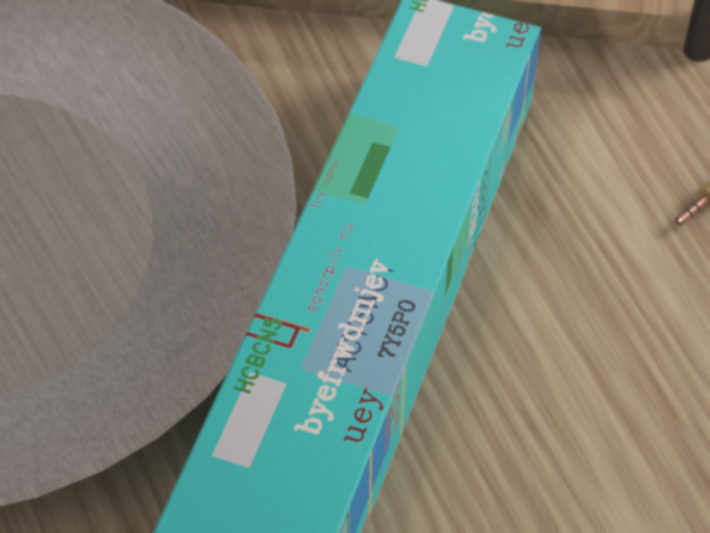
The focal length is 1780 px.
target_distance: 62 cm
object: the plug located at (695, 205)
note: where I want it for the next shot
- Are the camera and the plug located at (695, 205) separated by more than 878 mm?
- No
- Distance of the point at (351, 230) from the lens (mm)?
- 514 mm
